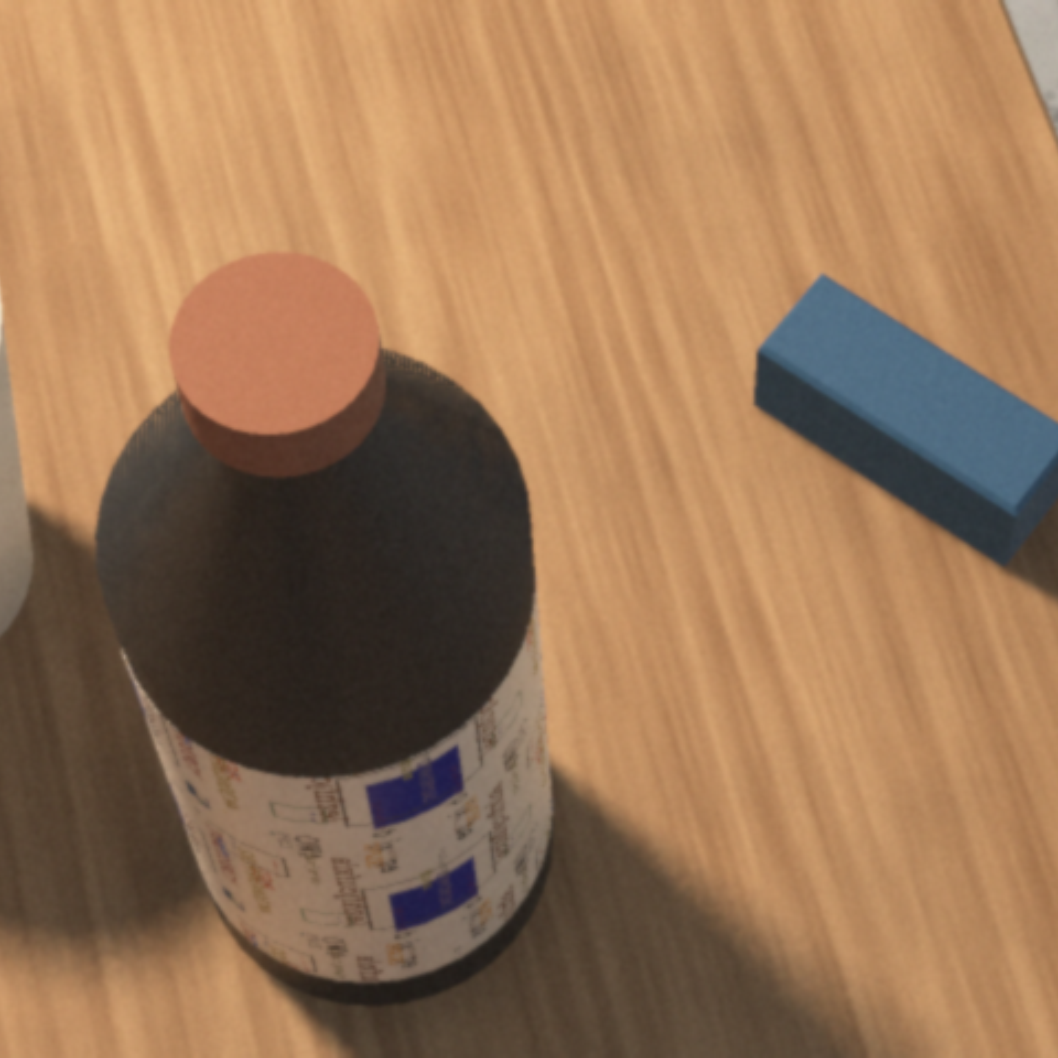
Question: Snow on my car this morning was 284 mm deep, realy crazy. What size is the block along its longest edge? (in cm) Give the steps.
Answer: Distance ≈ 64.4 cm
Opposite edges: (776, 329), (1049, 507)
Apparent span = √((1049 − 776)² + (507 − 329)²) = 326 px
Focal length ≈ 3130 px
Real span = distance × apparent span / focal length = 64.4 × 326 / 3130 = 6.7 cm
